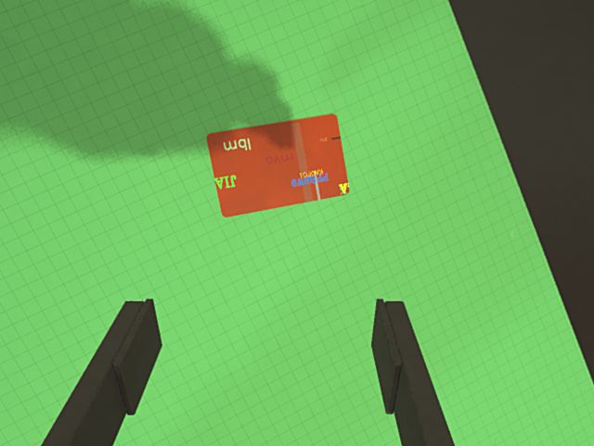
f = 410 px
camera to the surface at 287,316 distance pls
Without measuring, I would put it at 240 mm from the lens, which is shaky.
About 275 mm
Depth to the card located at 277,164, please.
About 266 mm
